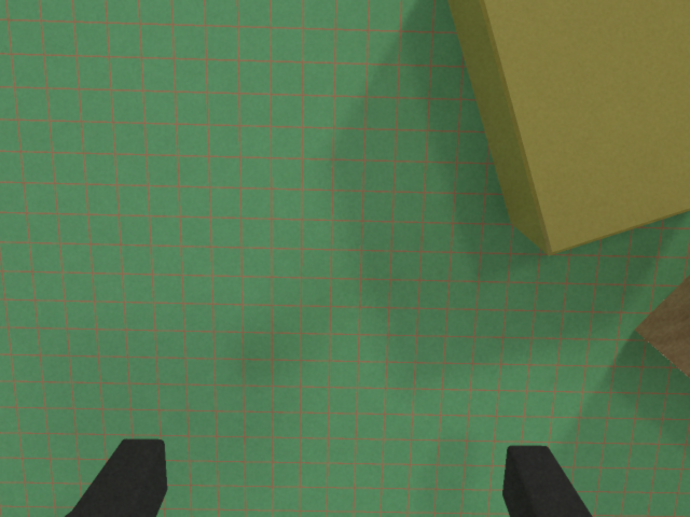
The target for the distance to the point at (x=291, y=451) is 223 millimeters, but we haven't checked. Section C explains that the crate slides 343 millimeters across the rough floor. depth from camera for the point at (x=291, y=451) Approximately 201 millimeters.
